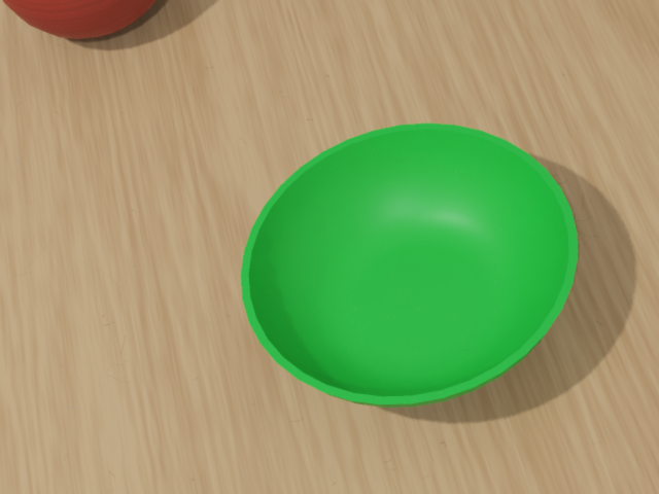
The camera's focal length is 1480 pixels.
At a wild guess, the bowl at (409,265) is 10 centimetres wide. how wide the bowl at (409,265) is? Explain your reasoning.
Depth ≈ 51.2 cm
Endpoints: (248, 319), (571, 211)
Size in the image = √((571 − 248)² + (319 − 211)²) = 341 px
Real size = depth × size in the image ÷ focal length = 51.2 × 341 ÷ 1480 = 11.8 cm
